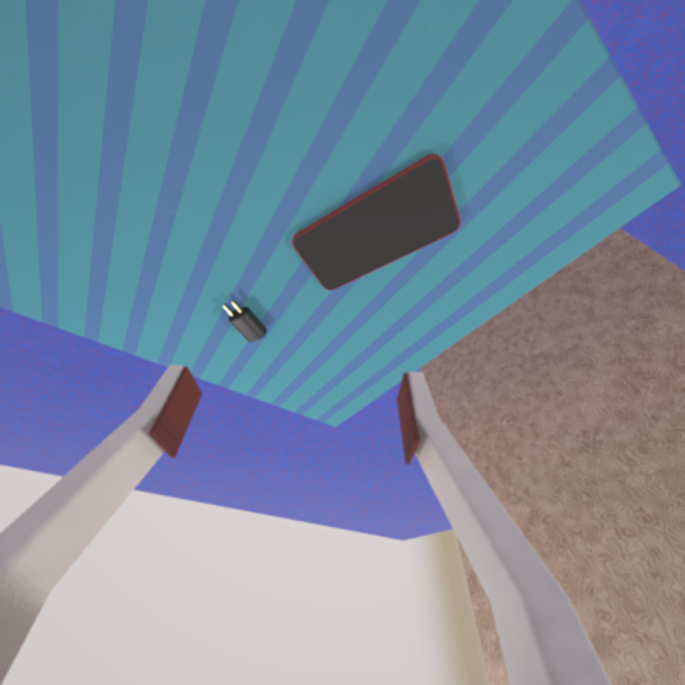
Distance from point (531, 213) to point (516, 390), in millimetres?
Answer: 468
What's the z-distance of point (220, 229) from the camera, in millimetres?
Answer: 288
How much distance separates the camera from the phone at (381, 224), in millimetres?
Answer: 274
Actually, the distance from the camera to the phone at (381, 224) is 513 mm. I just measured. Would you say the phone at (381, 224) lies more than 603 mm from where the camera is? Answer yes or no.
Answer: no
